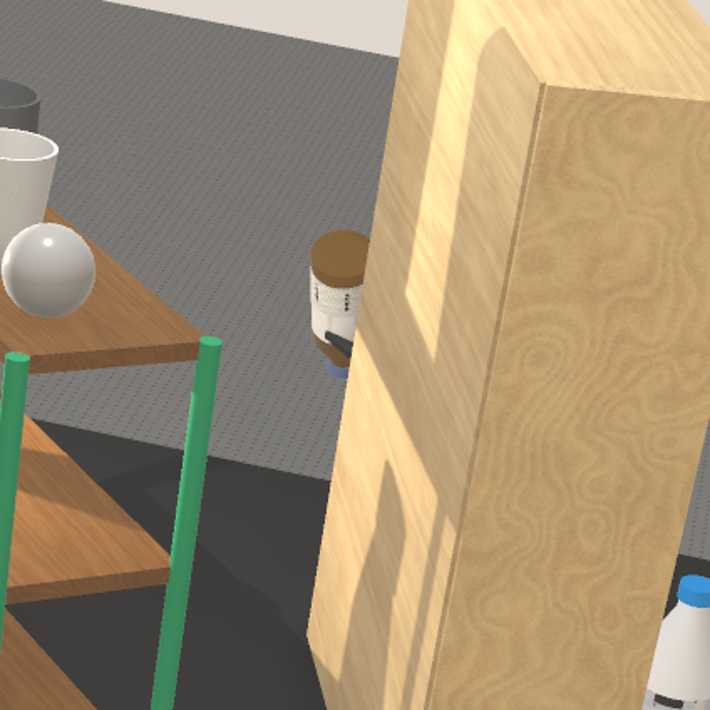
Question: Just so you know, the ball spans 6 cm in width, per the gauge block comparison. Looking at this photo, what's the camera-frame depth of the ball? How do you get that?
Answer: Real size ≈ 6.0 cm (given)
Edges: (2, 270), (94, 270)
Apparent size = 94 − 2 = 92 px
Focal length ≈ 2820 px
Distance from the camera = focal length × real size / apparent size = 2820 × 6.0 / 92 = 183.9 cm
